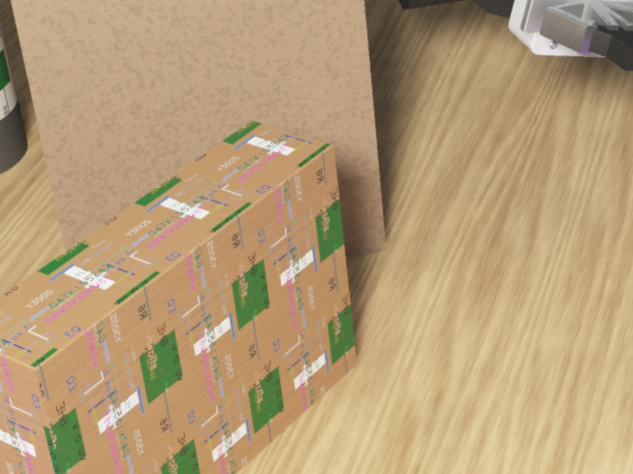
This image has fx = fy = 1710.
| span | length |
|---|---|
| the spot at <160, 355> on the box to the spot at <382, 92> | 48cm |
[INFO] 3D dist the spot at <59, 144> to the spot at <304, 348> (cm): 19.5
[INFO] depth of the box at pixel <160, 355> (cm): 85.1
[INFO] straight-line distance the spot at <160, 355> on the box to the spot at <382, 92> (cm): 48
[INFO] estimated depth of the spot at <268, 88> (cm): 102.4
